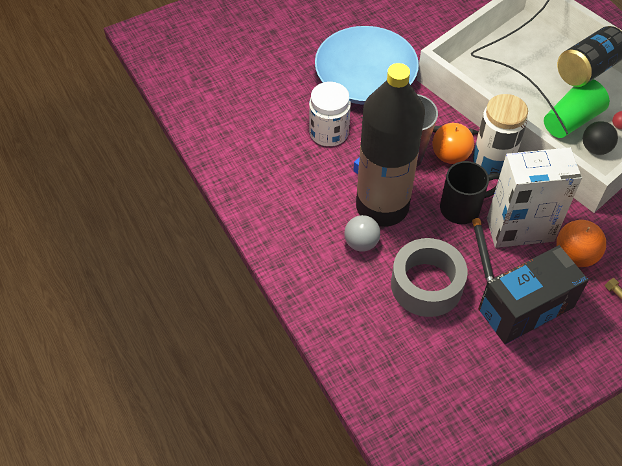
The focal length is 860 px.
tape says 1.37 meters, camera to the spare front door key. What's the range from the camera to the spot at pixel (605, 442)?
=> 2.12 meters
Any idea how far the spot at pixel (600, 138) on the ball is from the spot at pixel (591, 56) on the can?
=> 0.14 meters
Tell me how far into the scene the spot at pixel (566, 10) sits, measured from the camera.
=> 1.59 meters
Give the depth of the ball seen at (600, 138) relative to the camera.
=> 1.43 meters
